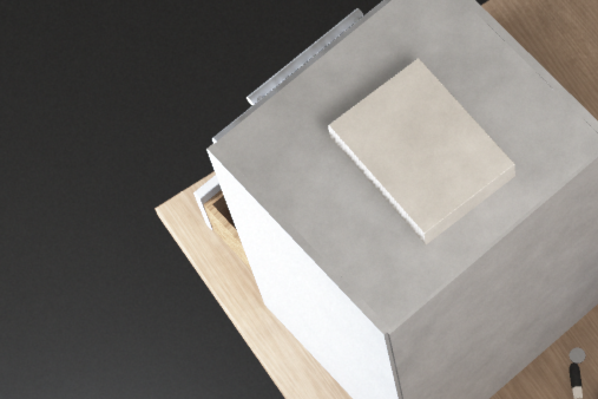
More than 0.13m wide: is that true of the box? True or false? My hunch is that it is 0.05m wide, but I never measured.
true
